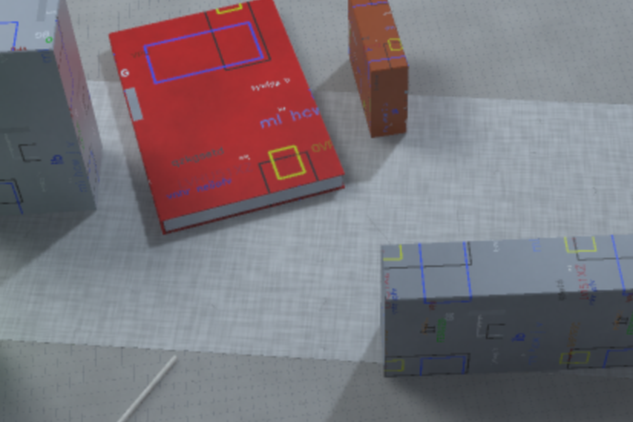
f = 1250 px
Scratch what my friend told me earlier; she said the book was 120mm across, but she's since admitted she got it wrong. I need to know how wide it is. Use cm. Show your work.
Distance from the camera ≈ 93.6 cm
Endpoints: (135, 135), (308, 88)
Span in pixels = √((308 - 135)² + (135 - 88)²) = 179 px
True span = distance from the camera × span in pixels / focal length = 93.6 × 179 / 1250 = 13.4 cm
